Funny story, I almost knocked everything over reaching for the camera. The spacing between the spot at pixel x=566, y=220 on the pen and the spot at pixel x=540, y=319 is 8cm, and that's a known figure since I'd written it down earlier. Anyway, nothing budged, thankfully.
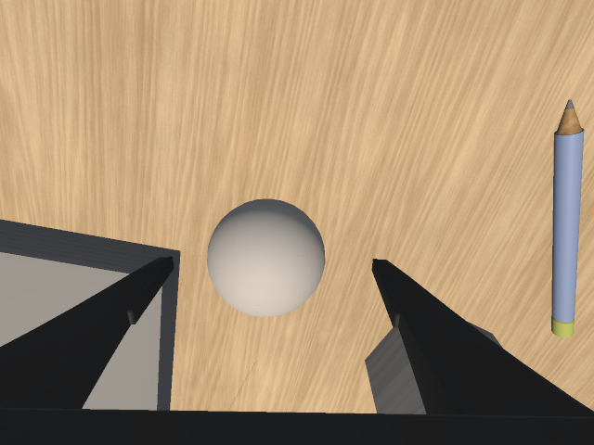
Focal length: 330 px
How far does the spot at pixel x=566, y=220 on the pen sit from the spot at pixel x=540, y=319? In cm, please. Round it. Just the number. 8
